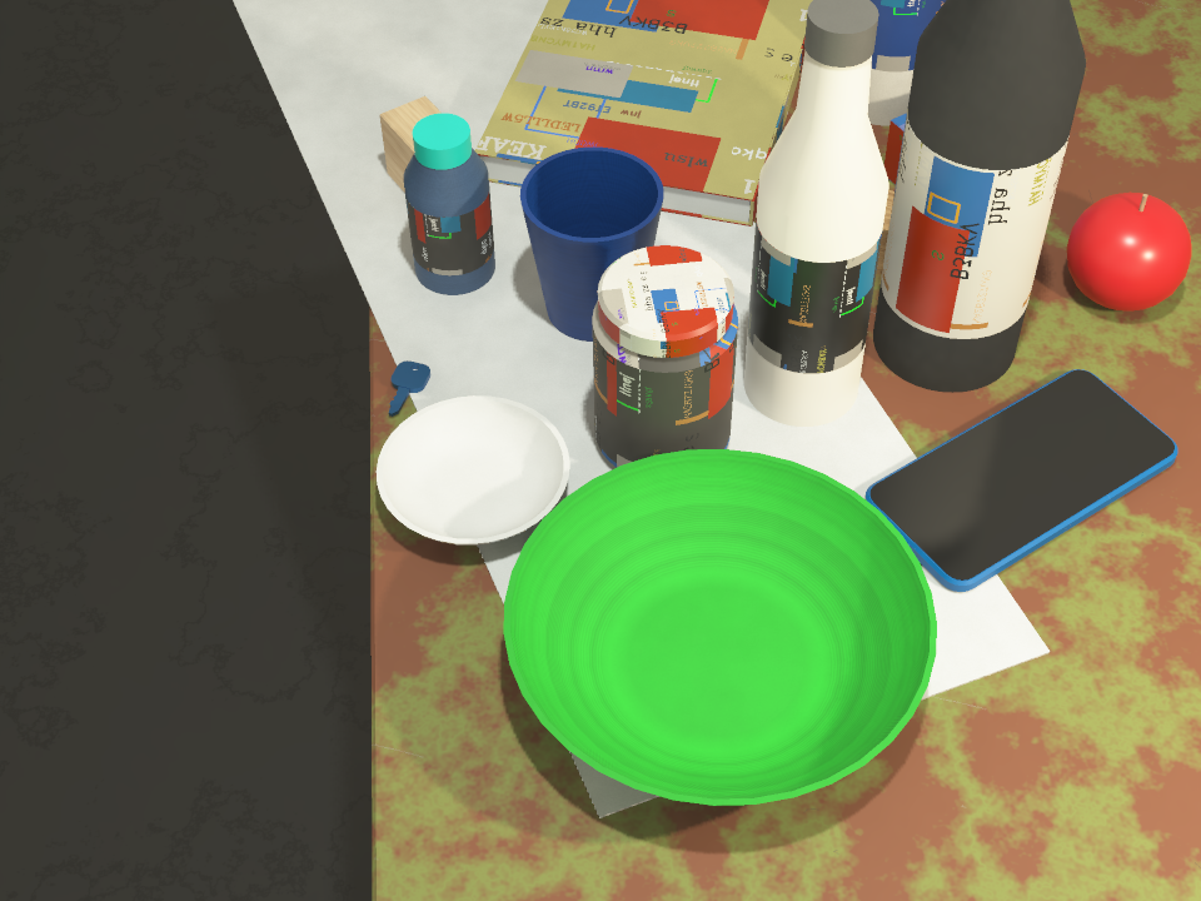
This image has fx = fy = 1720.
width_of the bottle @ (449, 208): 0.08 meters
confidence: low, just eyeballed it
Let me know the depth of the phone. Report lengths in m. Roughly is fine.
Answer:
0.85
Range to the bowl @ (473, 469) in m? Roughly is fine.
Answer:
0.86
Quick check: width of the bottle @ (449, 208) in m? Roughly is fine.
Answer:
0.04
